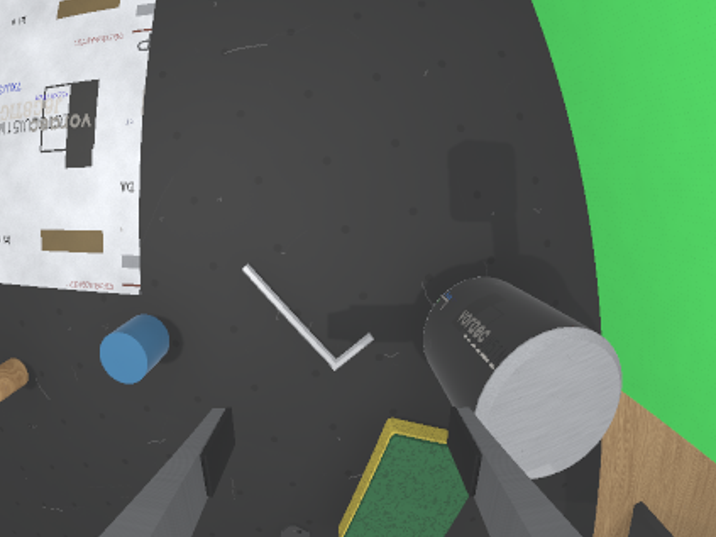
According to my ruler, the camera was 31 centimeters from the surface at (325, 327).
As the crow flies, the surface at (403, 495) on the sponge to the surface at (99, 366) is 27 centimeters.
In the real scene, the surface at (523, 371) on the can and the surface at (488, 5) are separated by 27 centimeters, point to point.
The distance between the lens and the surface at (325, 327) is 31 centimeters.
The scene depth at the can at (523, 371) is 18 centimeters.
